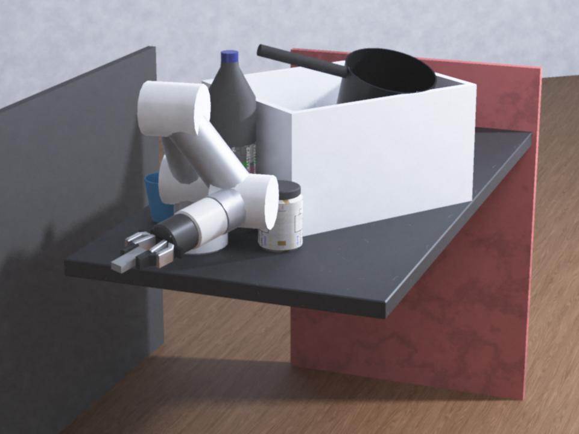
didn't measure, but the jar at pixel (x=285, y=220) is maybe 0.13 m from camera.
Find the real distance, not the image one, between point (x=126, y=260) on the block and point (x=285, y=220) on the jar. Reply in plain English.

0.36 m or so.

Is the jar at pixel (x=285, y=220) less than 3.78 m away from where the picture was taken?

Yes.

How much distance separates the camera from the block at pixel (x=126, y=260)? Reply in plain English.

Depth: 2.18 m.

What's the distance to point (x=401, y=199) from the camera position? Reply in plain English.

The camera is 2.66 m from point (x=401, y=199).

